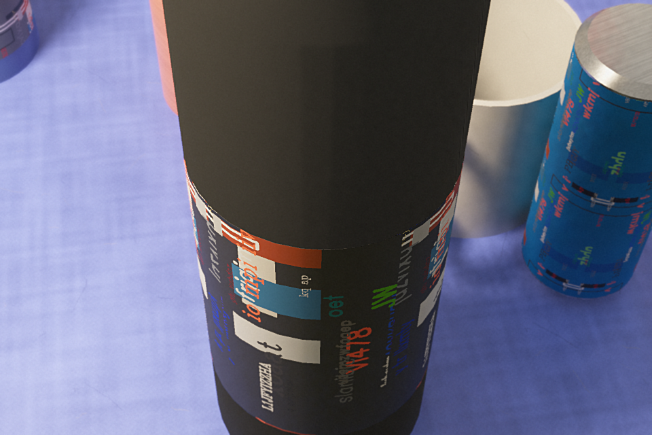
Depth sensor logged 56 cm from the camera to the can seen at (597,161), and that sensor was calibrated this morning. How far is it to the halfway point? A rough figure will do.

28 cm

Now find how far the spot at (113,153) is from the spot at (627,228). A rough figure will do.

35 cm

